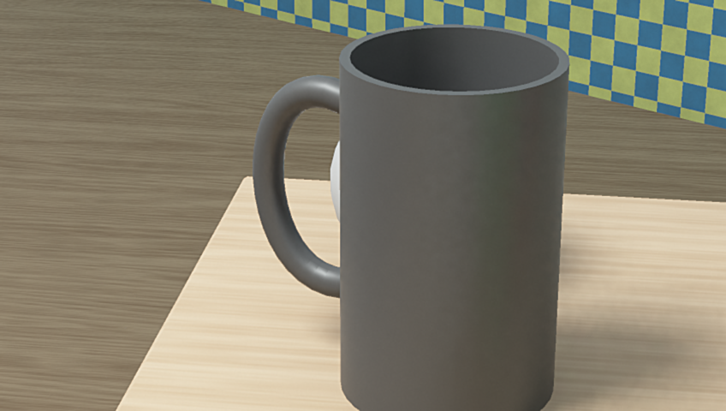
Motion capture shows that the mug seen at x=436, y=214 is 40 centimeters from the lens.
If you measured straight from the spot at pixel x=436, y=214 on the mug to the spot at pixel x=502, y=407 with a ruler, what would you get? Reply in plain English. I get 5.4 centimeters.
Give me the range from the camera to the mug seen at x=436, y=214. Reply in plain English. The camera is 40 centimeters from the mug seen at x=436, y=214.
